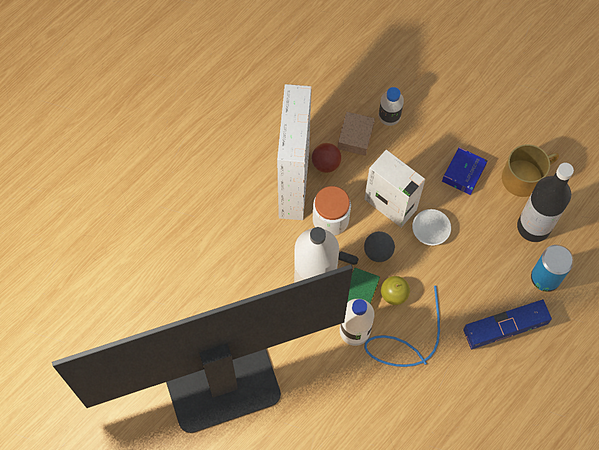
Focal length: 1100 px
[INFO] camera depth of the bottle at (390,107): 2.4 m
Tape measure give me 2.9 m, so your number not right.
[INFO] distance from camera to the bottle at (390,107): 2.9 m
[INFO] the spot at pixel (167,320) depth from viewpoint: 2.8 m
